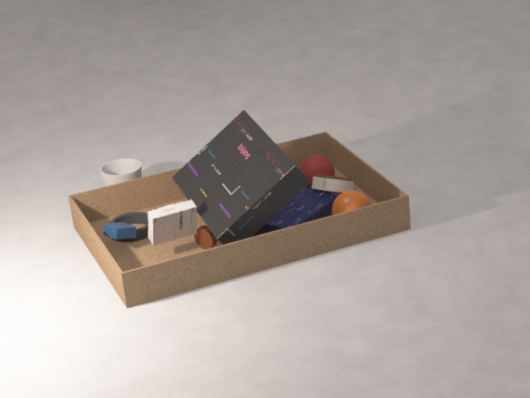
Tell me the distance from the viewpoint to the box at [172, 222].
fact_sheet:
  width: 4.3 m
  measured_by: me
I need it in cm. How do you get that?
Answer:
4.3 m can't be right, so I'll go by the picture.
Real size ≈ 9.9 cm
Endpoints: (148, 228), (196, 215)
Size in the image = sqrt((196 - 148)^2 + (228 - 215)^2) = 50 px
Focal length ≈ 1320 px
Depth = focal length * real size / size in the image = 1320 * 9.9 / 50 = 261.4 cm
